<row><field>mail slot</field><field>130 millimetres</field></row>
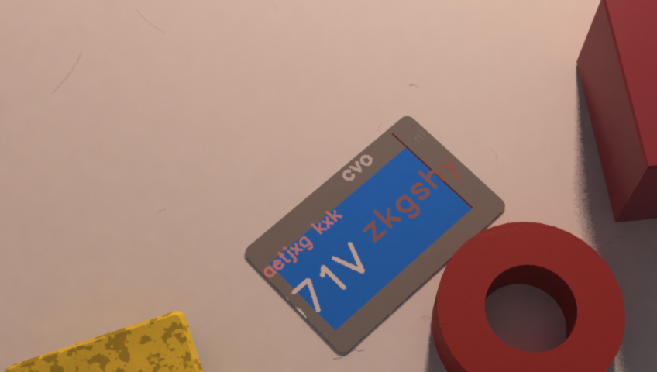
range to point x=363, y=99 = 460 millimetres
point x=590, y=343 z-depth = 399 millimetres
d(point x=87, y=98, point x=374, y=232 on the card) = 125 millimetres
